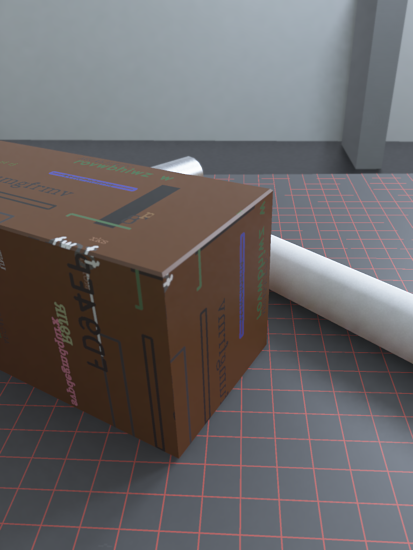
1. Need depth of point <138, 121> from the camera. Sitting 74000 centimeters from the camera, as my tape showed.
74000 centimeters can't be right. It looks like about 316 centimeters.
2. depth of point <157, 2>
approx. 280 centimeters
